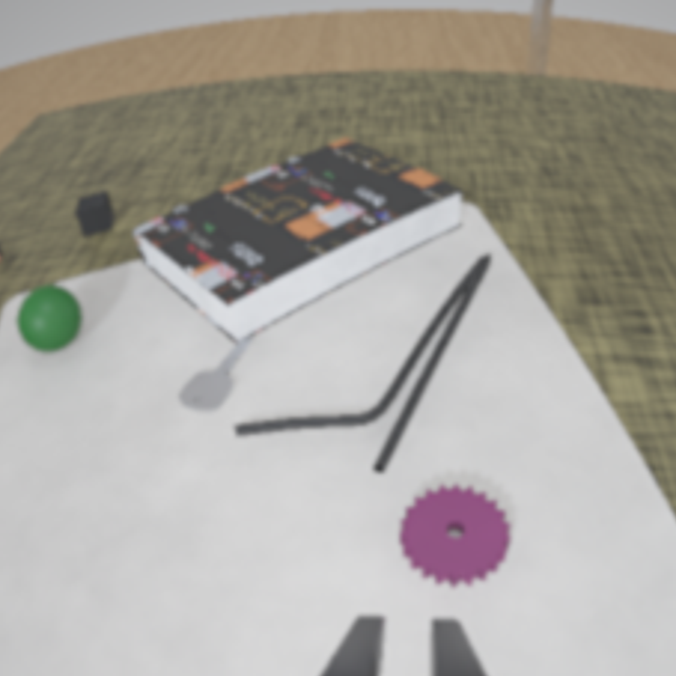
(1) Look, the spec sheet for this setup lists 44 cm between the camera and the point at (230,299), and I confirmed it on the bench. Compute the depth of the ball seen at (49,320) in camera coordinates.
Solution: about 44.4 cm
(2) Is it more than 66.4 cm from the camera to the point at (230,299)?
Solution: no
